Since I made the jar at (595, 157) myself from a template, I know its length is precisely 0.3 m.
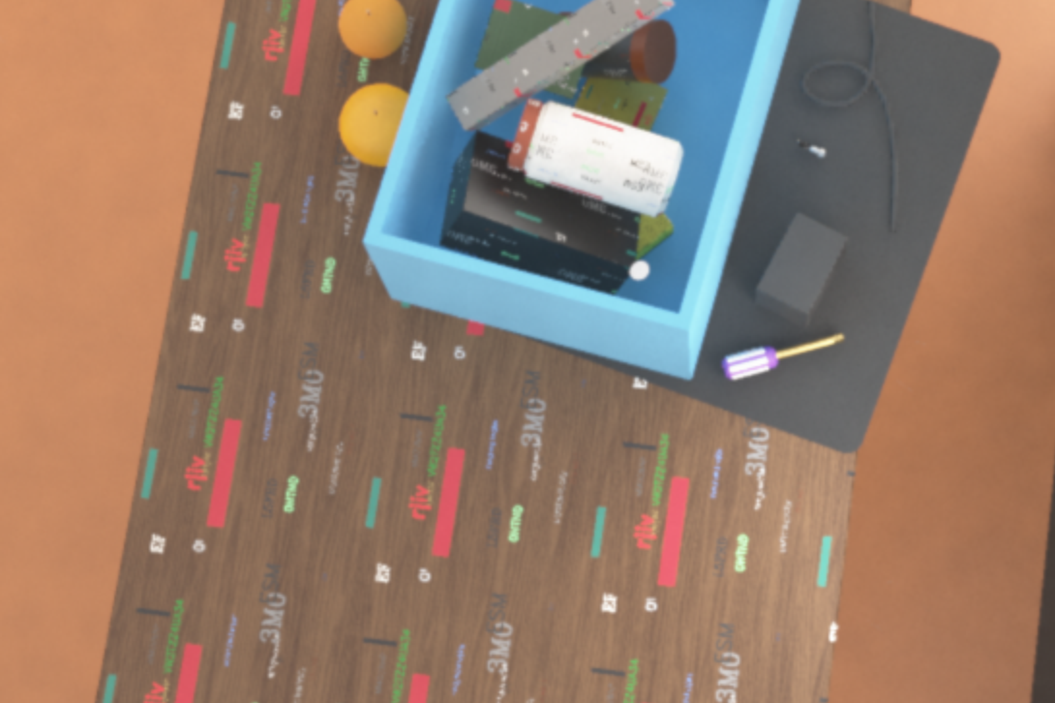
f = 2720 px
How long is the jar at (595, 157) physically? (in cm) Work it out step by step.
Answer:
Actual size ≈ 30.0 cm (given)
There's nothing to calculate: the length is 30.0 cm.
